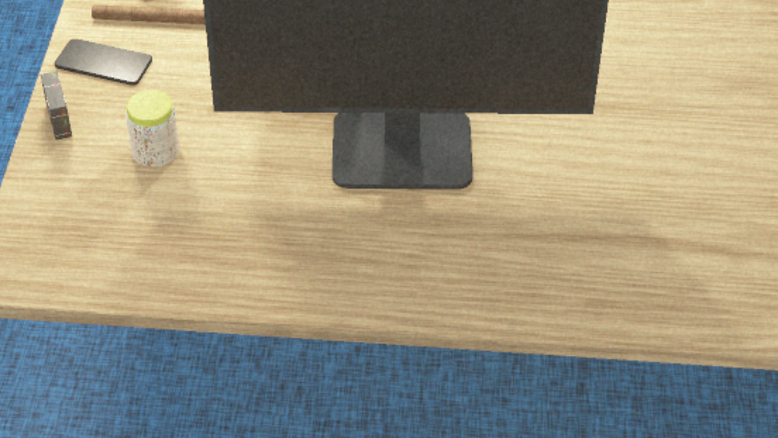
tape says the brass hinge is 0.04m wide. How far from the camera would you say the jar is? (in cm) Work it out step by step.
Real span ~ 7.4 cm
Endpoints: (129, 131), (176, 125)
Span in the image = sqrt((176 - 129)**2 + (131 - 125)**2) = 47 px
Focal length ~ 1560 px
Depth = focal length * real span / span in the image = 1560 * 7.4 / 47 = 245.6 cm
